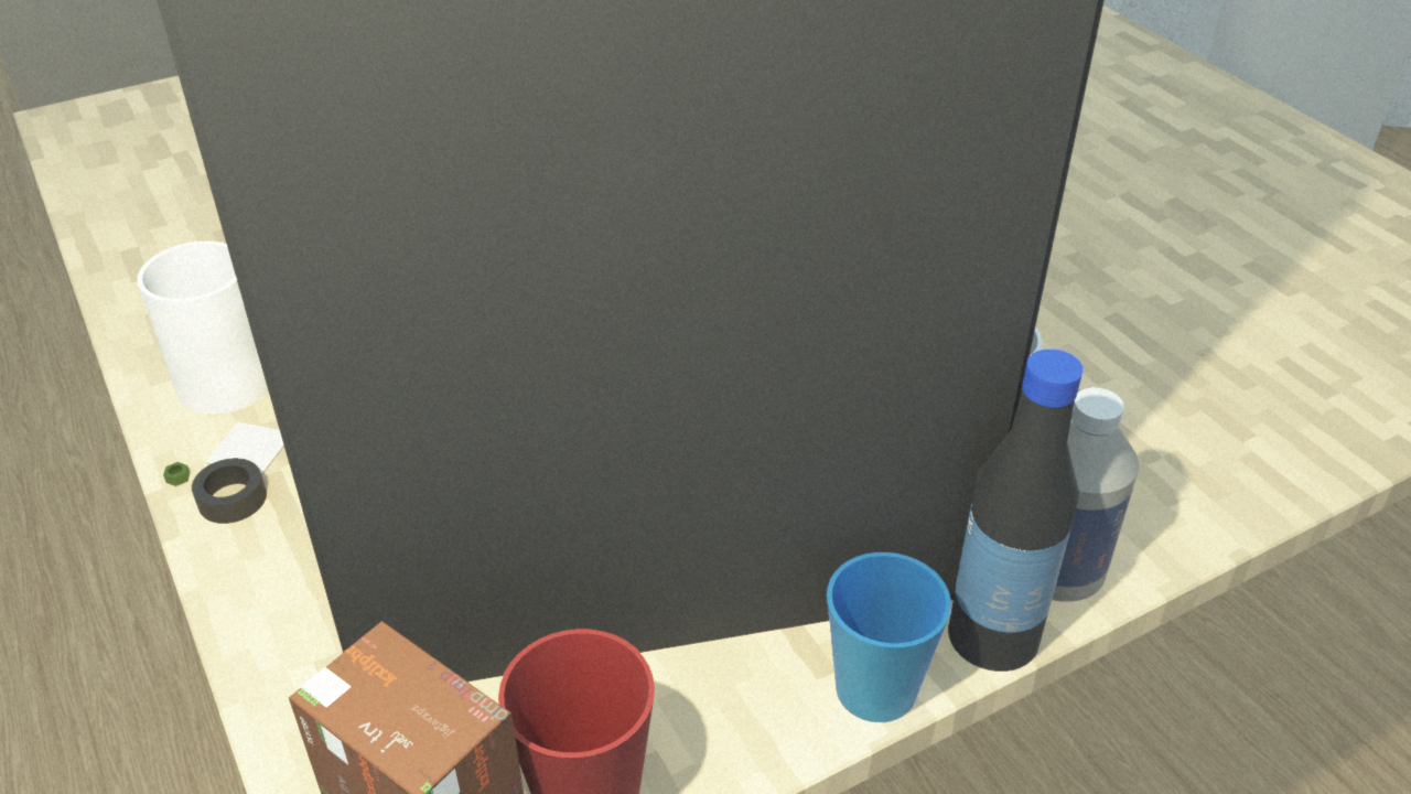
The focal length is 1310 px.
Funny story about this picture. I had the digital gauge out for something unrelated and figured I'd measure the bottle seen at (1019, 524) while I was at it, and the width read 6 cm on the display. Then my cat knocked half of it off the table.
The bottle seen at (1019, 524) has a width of 6 cm.
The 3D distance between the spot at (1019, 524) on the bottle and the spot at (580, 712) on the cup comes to 29 cm.
